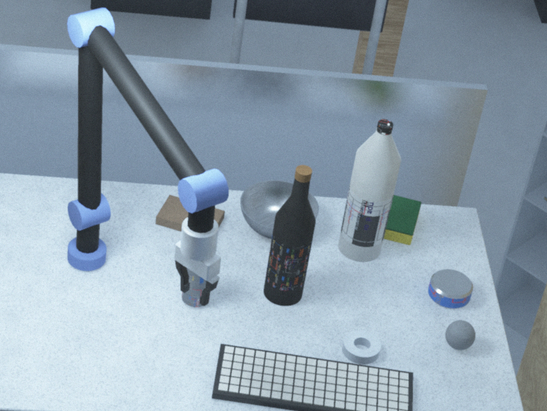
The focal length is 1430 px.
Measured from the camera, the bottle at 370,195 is 2.8 metres away.
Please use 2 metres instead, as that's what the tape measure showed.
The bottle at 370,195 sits 2 metres from the camera.
